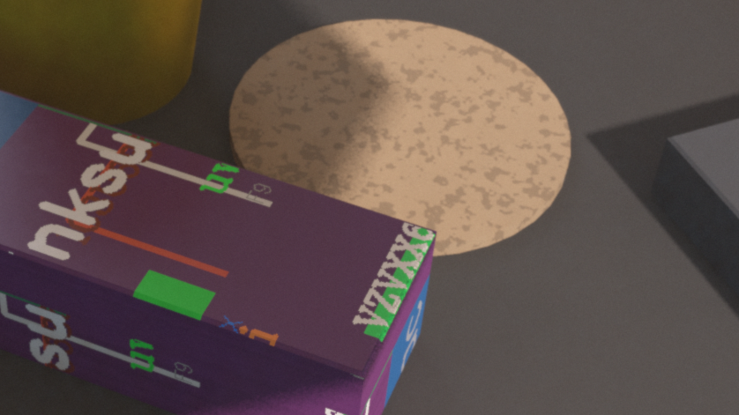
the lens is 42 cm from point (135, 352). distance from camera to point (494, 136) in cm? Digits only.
52.7
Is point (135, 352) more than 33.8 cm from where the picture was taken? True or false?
True.
